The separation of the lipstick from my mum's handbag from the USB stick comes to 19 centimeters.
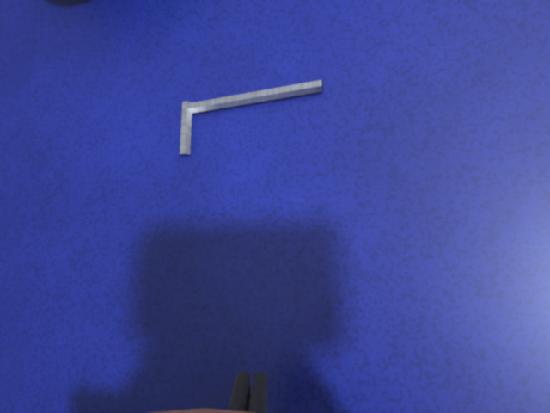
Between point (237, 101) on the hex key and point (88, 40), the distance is 9.5 centimeters.
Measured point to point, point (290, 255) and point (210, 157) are 5.2 centimeters apart.
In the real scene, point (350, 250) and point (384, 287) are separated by 1.6 centimeters, point to point.
